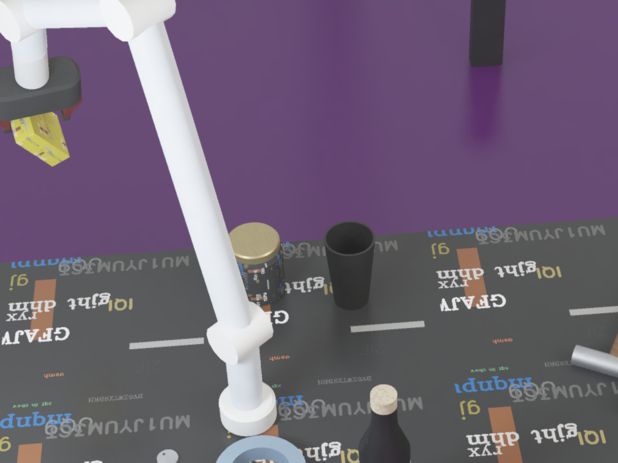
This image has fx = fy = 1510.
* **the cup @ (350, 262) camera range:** 2.02 m
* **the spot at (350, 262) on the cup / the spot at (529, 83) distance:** 1.79 m
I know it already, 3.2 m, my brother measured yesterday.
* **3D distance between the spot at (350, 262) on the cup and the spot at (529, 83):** 3.2 m
